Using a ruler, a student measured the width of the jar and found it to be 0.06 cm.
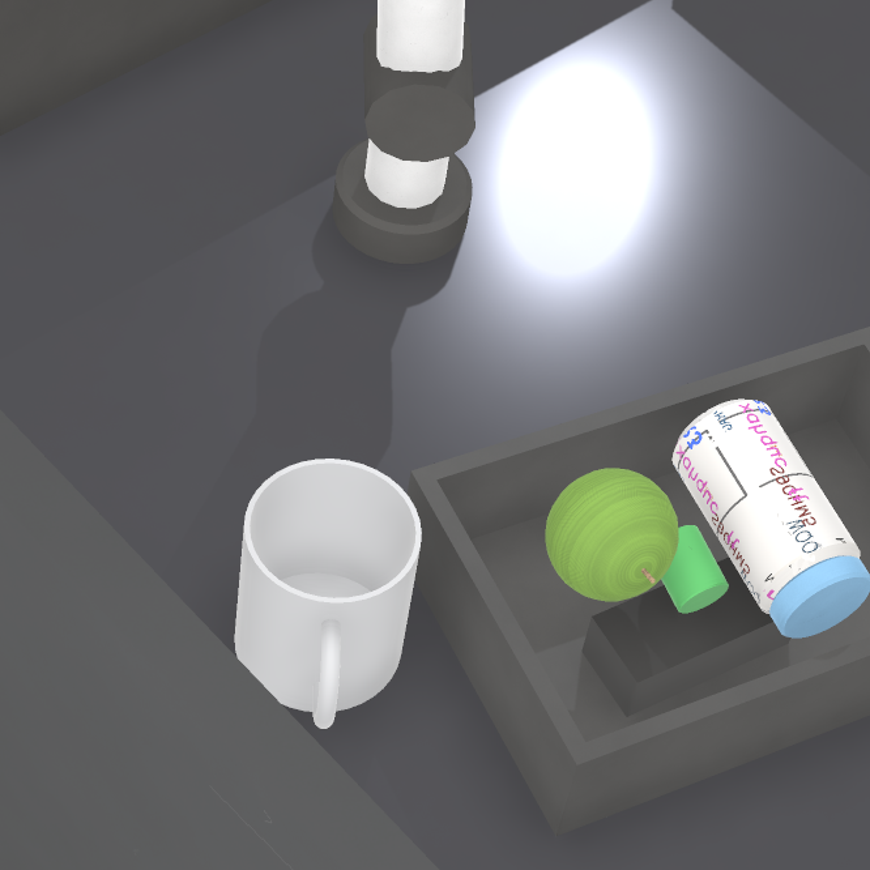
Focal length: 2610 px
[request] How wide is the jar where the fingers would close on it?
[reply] About 0.06 m, going by the photo. Is 0.06 cm a typo?
